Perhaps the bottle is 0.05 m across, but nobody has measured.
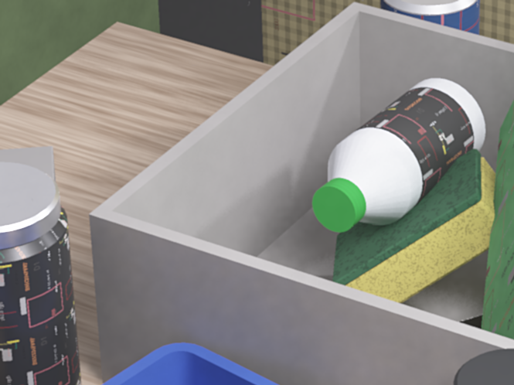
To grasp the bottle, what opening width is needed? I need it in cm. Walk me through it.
Distance from the camera ≈ 156.1 cm
Opposite edges: (367, 122), (424, 196)
Span in pixels = √((424 − 367)² + (196 − 122)²) = 93 px
Focal length ≈ 2560 px
Real span = distance from the camera × span in pixels / focal length = 156.1 × 93 / 2560 = 5.7 cm
